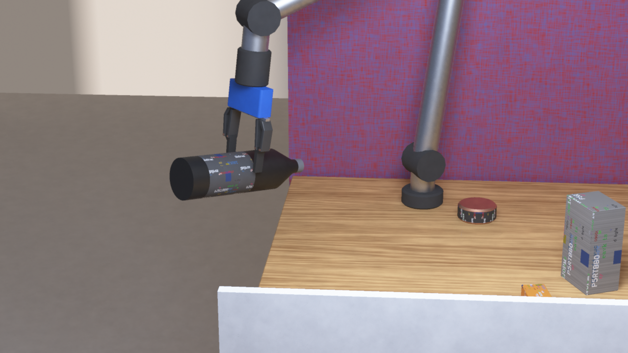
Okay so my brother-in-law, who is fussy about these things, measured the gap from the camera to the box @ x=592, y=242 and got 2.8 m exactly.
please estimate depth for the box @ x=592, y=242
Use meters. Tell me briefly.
The depth of the box @ x=592, y=242 is 2.8 m.
